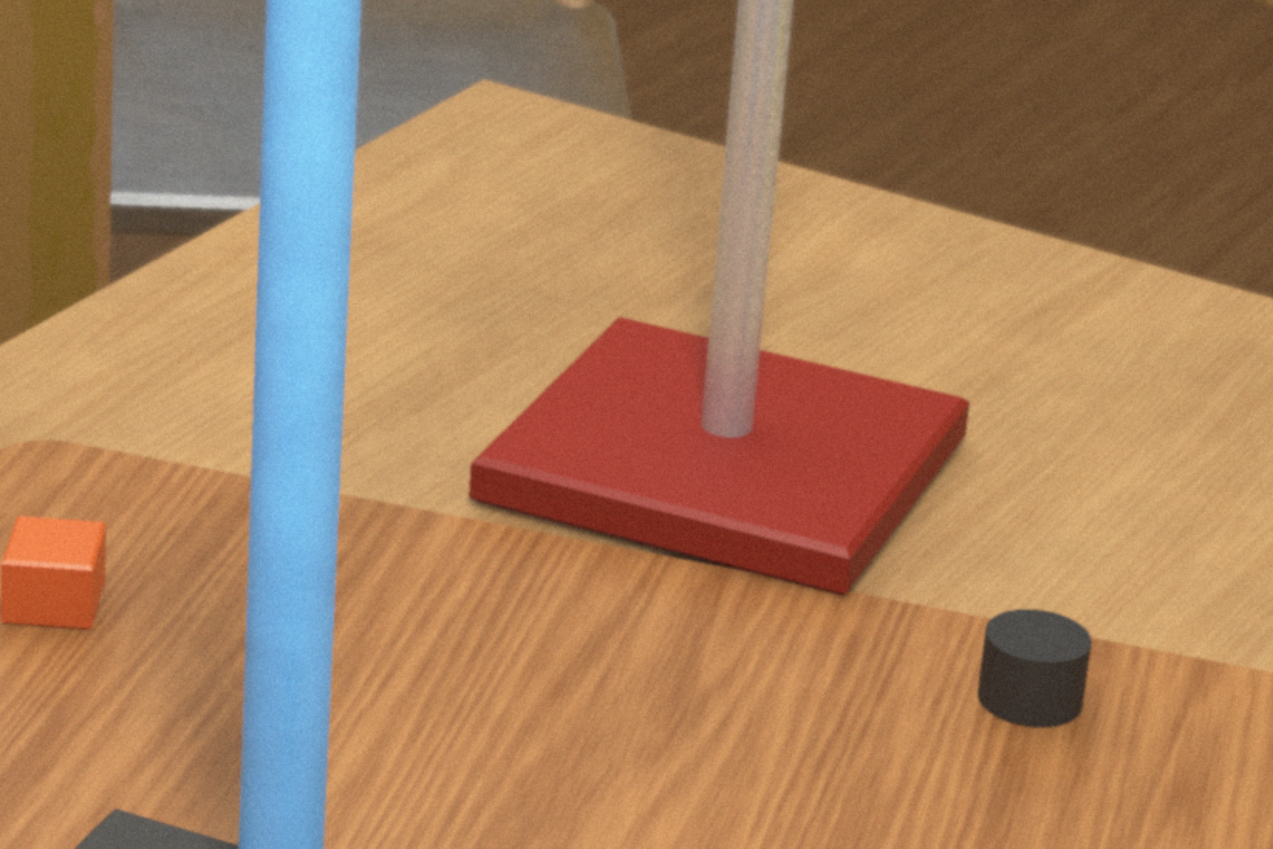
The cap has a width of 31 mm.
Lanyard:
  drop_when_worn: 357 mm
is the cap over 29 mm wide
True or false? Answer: true
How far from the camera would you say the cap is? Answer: 1106 mm
